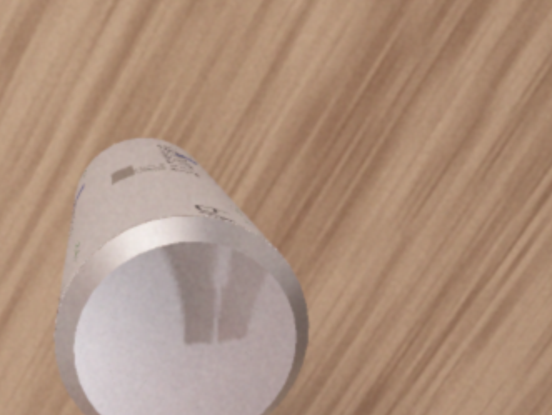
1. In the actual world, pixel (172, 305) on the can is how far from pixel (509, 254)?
roughly 21.3 cm
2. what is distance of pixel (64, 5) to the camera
roughly 23.6 cm
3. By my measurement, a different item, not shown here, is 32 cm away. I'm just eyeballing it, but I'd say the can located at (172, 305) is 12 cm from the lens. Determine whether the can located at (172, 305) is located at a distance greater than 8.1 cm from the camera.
yes
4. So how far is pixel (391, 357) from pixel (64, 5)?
roughly 19.7 cm
